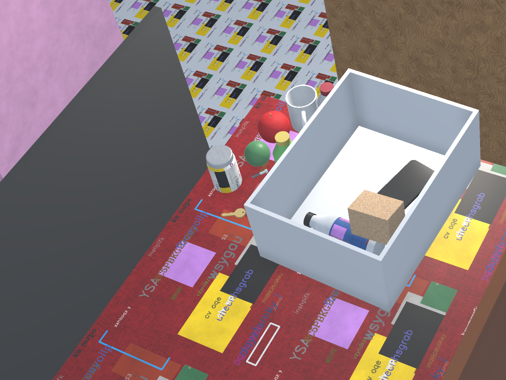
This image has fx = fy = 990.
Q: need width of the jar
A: 0.06 m
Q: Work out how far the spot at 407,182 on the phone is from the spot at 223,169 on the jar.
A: 0.39 m
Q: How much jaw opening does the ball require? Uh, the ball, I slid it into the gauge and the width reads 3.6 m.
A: It looks closer to 0.05 m, so I'd double-check that 3.6 m.
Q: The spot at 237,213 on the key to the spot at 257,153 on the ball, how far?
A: 0.14 m
